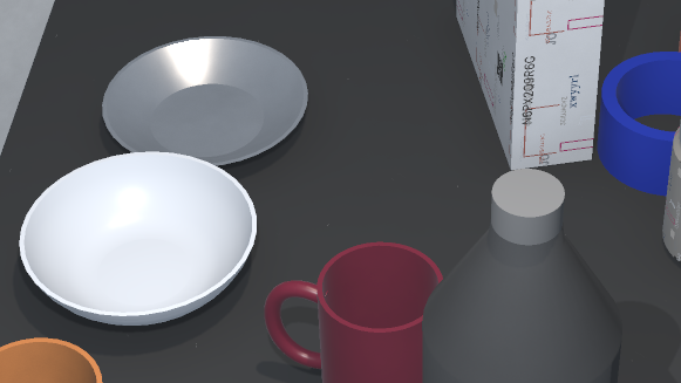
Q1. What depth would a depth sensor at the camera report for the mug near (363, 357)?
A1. 99.8 cm.

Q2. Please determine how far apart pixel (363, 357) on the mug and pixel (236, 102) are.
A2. 33.6 cm.

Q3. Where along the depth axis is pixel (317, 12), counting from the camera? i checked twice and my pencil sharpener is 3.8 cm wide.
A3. 136.5 cm.

